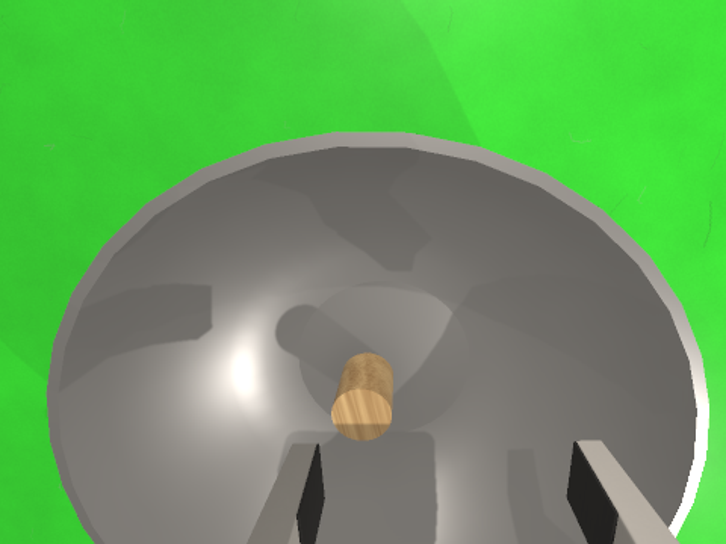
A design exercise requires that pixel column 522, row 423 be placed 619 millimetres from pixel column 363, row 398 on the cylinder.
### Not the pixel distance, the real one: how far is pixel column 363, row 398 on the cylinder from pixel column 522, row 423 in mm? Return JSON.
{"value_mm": 66}

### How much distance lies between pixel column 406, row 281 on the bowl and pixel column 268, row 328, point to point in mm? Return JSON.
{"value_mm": 58}

